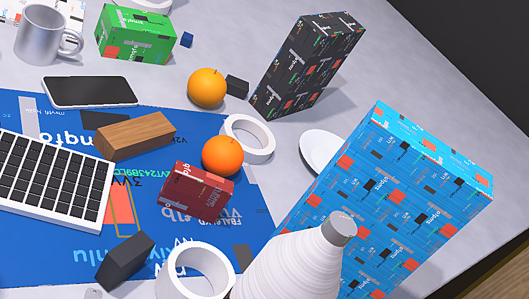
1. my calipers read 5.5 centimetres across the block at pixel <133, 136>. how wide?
5.5 centimetres
